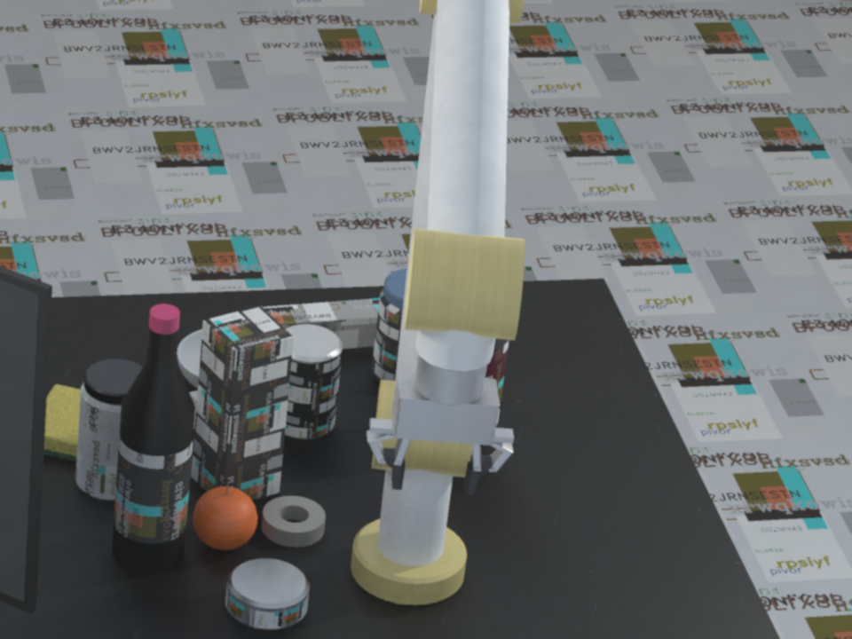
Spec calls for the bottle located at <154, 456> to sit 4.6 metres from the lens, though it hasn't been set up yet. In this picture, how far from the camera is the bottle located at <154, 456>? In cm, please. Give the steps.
Real span: about 7.5 cm
Endpoints: (119, 436), (191, 441)
Span in pixels = sqrt((191 - 119)^2 + (441 - 436)^2) = 72 px
Focal length: about 3570 px
Distance from the camera = focal length * real span / span in pixels = 3570 * 7.5 / 72 = 371.9 cm
